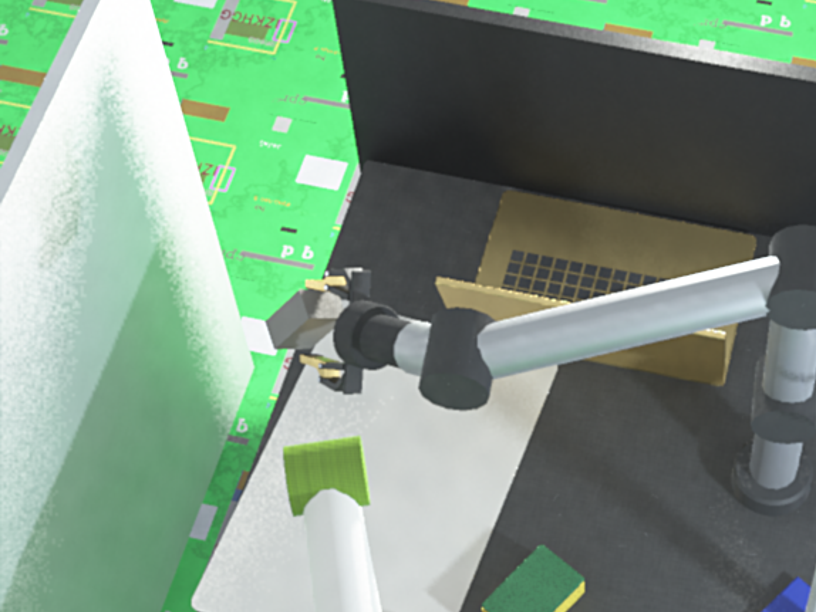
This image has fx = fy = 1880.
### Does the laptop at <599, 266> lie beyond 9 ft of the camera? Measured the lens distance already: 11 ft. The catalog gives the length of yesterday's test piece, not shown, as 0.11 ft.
Yes

